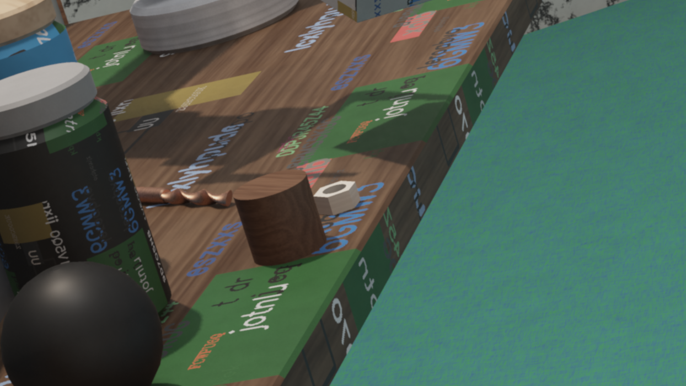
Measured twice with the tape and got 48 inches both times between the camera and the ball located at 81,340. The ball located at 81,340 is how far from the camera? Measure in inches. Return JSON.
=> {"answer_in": 48}
